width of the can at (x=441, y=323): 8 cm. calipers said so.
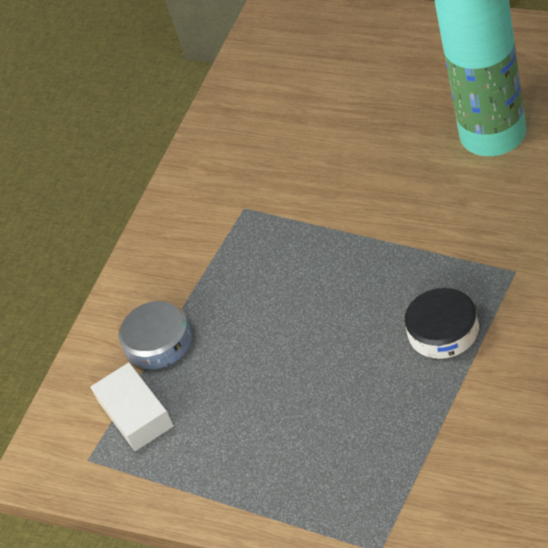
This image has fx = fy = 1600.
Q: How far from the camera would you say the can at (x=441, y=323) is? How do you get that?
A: True span = 8.0 cm (your figure)
Opposite edges: (406, 330), (477, 316)
Span in the image = √((477 − 406)² + (330 − 316)²) = 72 px
Distance = focal length × true span / span in the image = 1600 × 8.0 / 72 = 177.8 cm
